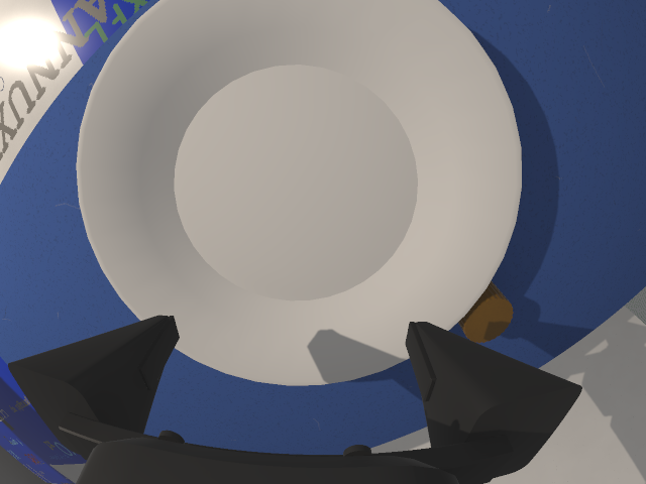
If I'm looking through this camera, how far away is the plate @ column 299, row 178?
12.5 cm
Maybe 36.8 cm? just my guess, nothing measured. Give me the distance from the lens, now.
12.5 cm
